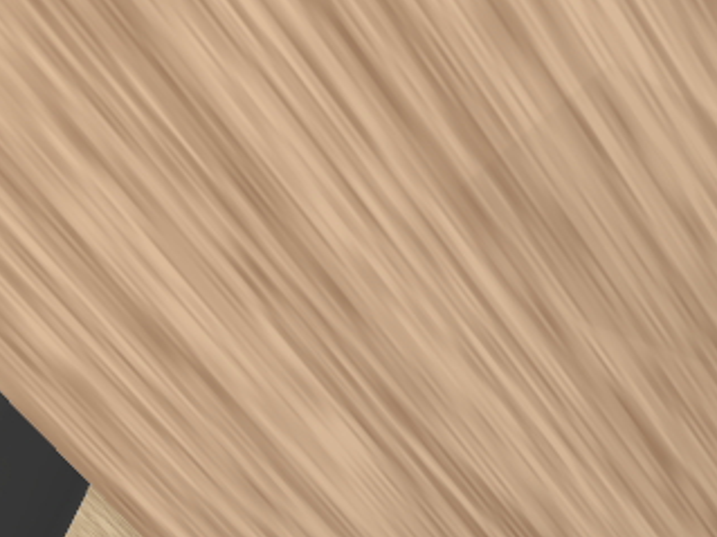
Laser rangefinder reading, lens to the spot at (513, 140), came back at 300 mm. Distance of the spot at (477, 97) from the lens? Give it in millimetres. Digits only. 297
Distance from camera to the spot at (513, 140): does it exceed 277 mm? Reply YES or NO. YES
